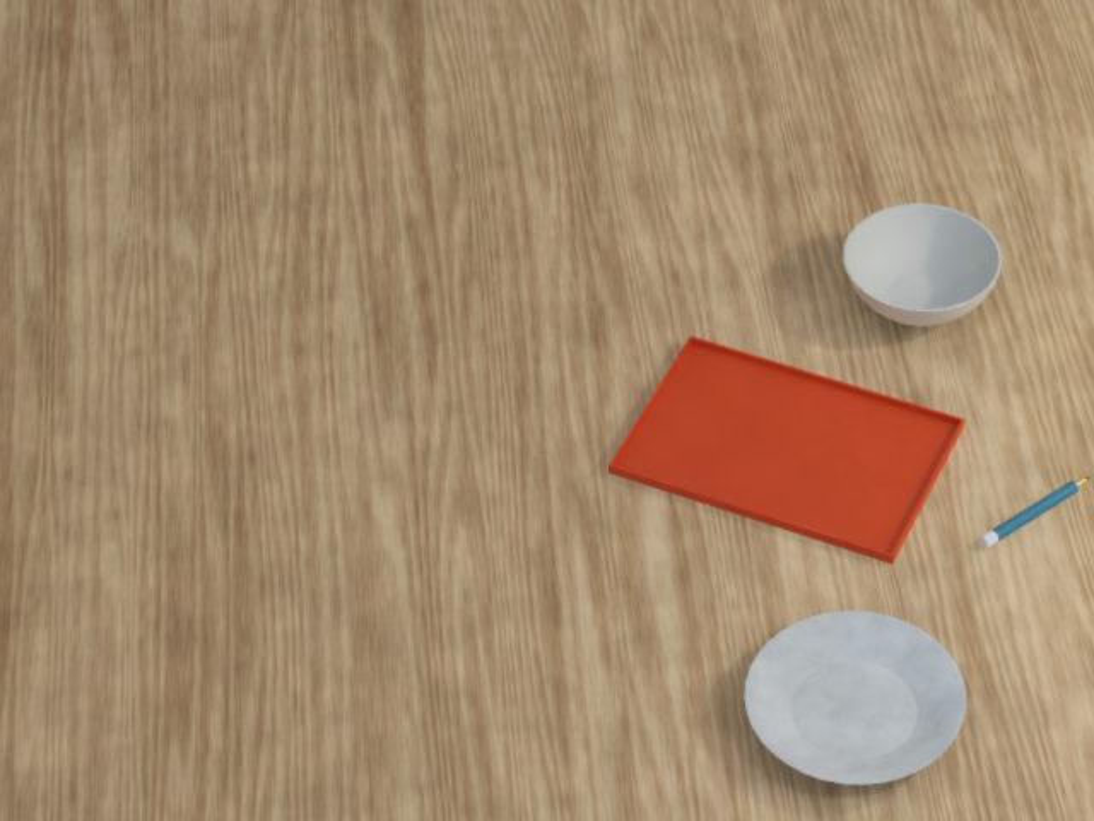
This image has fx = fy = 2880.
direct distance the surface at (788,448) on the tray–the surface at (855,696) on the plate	0.32 m
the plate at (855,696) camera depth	2.66 m
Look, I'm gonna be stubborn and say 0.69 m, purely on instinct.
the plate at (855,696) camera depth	2.66 m
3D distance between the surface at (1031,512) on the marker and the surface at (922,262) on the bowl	0.37 m
